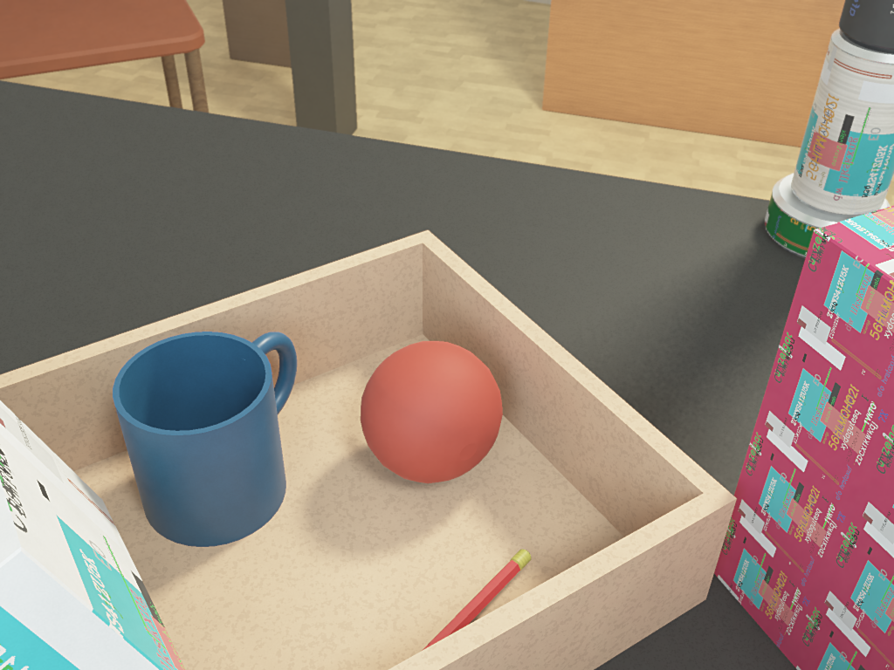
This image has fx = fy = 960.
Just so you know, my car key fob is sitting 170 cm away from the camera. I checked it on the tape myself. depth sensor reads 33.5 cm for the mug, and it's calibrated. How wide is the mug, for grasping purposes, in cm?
about 5.5 centimeters
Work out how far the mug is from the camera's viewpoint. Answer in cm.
33.5 centimeters
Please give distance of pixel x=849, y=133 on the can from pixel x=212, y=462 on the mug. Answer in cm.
about 34.5 centimeters
